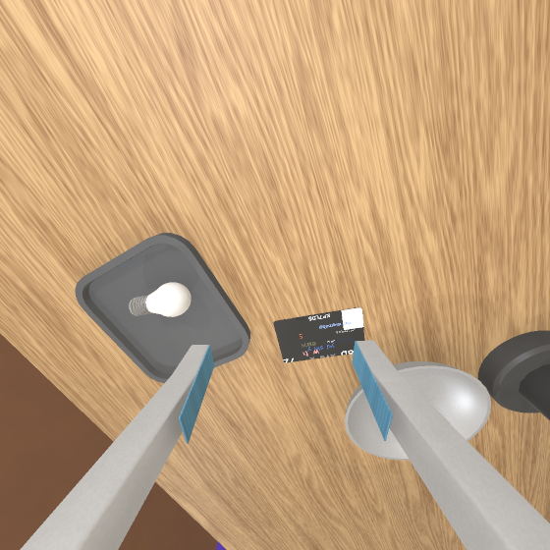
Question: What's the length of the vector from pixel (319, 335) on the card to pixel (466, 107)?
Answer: 0.204 metres.

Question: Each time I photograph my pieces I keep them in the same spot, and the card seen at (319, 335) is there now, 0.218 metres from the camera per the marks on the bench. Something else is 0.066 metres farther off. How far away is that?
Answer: 0.284 metres.

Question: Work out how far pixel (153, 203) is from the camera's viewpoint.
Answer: 0.177 metres.

